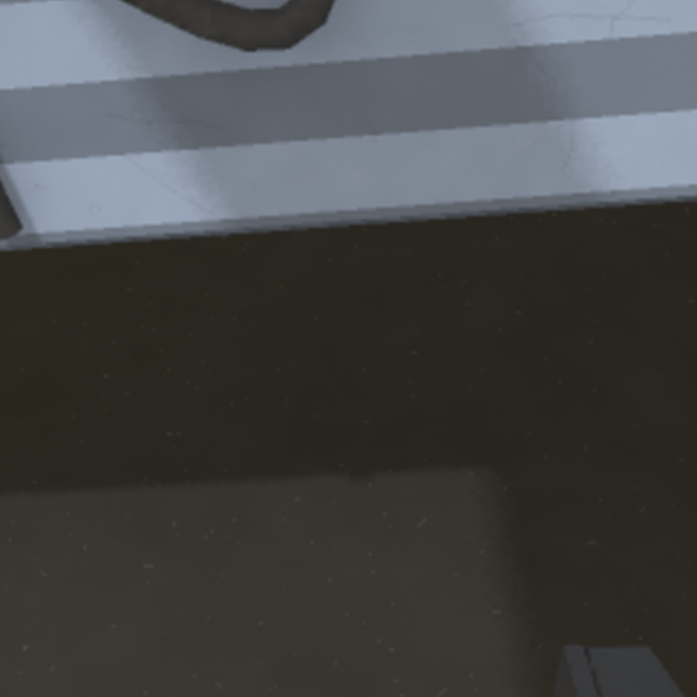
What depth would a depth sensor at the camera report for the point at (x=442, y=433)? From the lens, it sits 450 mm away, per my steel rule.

450 mm.

